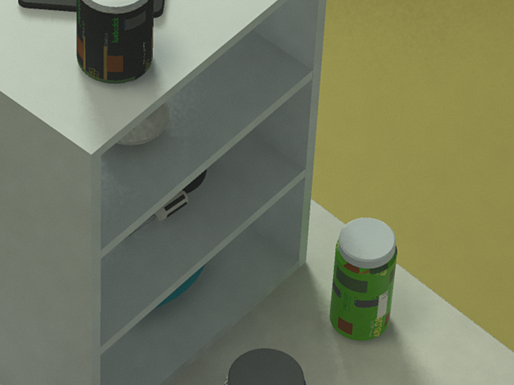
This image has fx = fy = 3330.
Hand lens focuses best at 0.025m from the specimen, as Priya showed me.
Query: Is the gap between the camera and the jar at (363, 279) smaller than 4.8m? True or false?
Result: True
